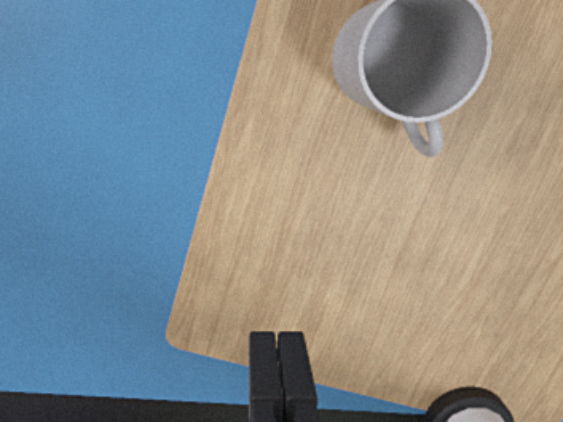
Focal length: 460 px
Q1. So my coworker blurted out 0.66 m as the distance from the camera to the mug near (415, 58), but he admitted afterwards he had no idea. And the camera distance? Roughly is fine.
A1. about 0.39 m

